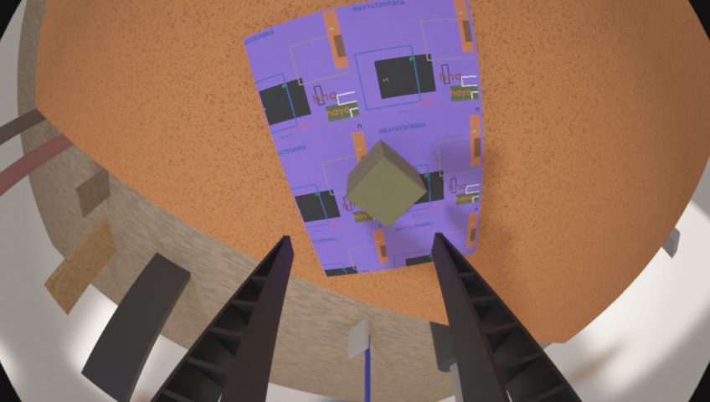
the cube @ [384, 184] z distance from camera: 0.141 metres
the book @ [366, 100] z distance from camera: 0.149 metres
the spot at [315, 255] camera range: 0.235 metres
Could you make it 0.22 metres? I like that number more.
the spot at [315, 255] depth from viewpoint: 0.235 metres
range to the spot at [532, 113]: 0.153 metres
